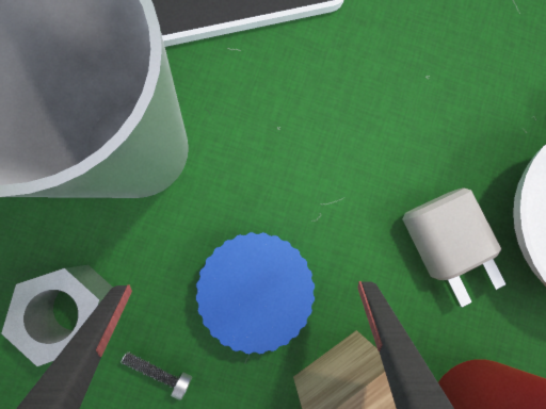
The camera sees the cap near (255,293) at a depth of 150 mm.
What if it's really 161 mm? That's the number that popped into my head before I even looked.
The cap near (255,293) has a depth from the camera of 150 mm.
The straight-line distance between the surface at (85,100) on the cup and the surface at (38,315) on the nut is 109 mm.
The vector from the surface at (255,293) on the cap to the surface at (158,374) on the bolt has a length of 63 mm.
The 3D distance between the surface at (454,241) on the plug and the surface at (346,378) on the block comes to 89 mm.
